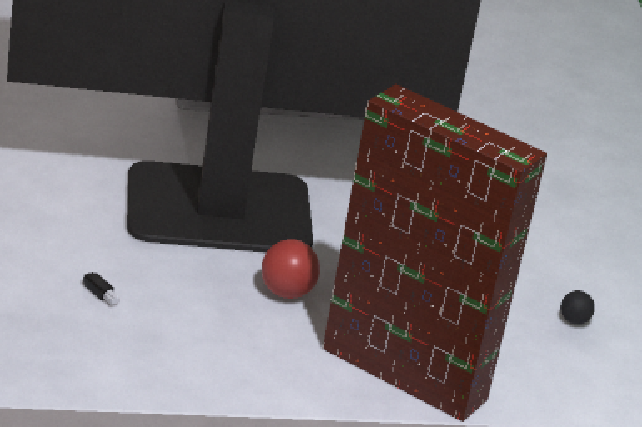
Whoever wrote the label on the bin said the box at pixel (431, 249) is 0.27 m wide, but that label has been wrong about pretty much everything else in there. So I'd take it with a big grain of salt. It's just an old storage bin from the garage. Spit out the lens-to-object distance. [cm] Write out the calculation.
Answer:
True size ≈ 19.3 cm
Edges: (344, 232), (518, 274)
Size in the image = √((518 - 344)² + (274 - 232)²) = 179 px
Focal length ≈ 2030 px
Depth = focal length · true size / size in the image = 2030 · 19.3 / 179 = 218.9 cm
